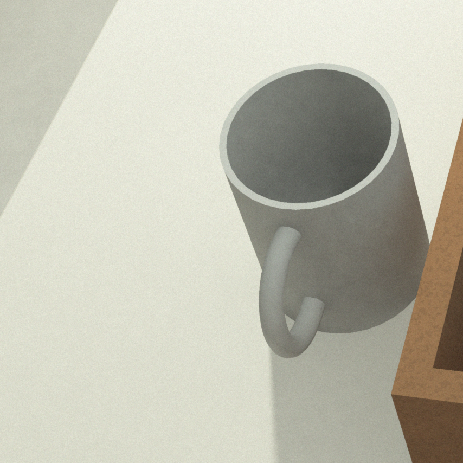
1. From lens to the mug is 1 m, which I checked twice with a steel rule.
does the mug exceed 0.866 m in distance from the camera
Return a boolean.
true
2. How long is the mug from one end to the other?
The overall length of the mug works out to 0.153 m.
